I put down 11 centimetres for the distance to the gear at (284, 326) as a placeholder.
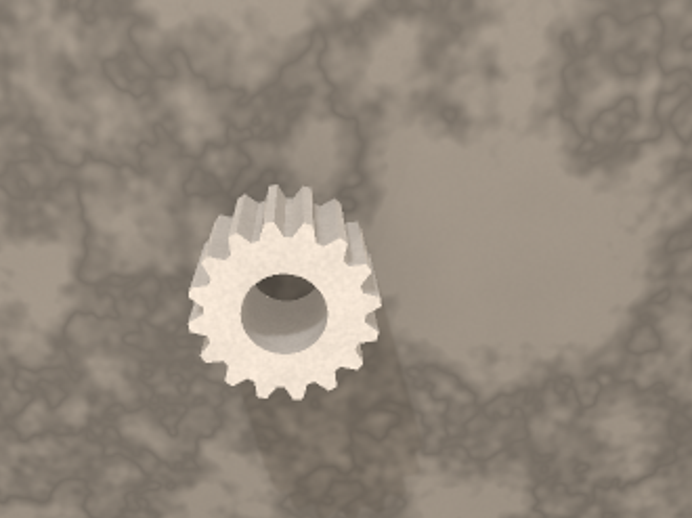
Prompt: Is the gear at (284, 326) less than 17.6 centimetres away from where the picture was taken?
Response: yes

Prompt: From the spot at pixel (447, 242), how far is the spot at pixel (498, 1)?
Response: roughly 4 centimetres

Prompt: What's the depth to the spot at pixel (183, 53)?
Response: roughly 13.3 centimetres

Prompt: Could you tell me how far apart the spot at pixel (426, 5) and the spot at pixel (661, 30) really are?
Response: roughly 3.8 centimetres

